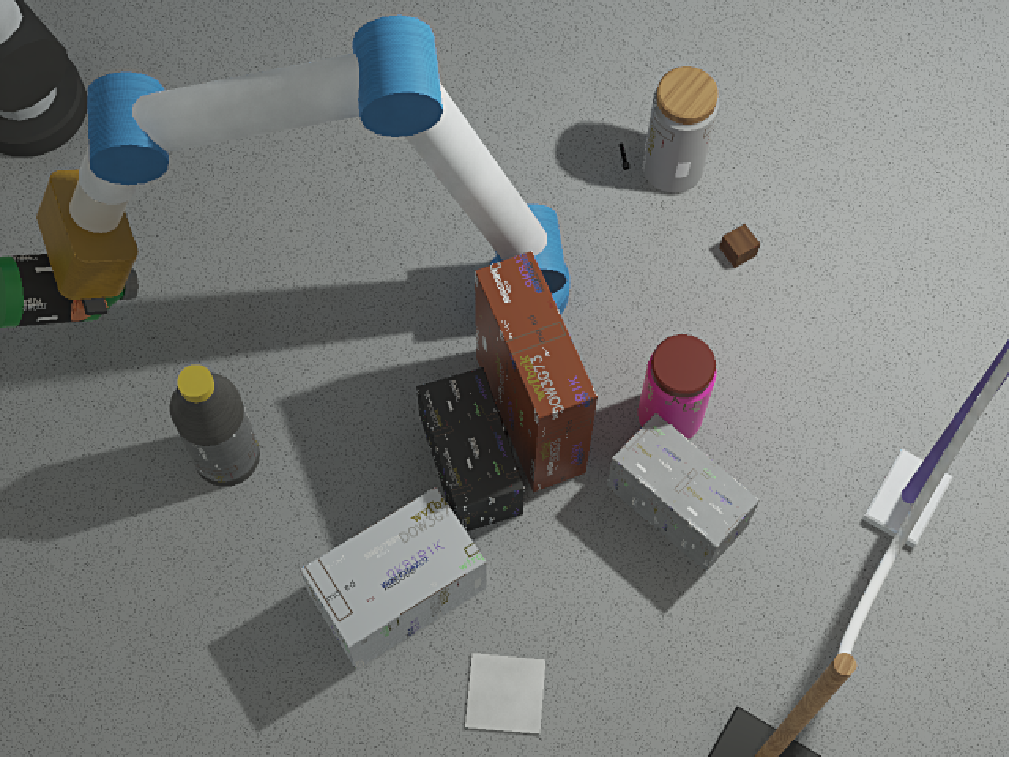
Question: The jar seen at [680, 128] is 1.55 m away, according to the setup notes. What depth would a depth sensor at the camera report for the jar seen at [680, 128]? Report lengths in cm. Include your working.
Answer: Distance ≈ 155.0 cm (given)
No estimate is needed, so the answer is 155.0 cm.
